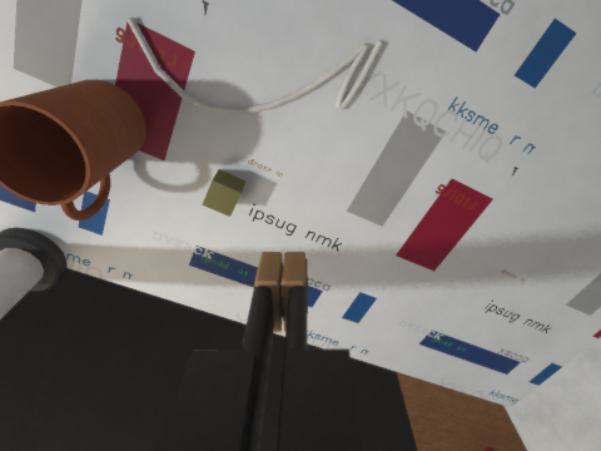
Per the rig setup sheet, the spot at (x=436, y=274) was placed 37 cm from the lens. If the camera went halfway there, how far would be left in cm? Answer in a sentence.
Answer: That comes to 18.5 centimeters.
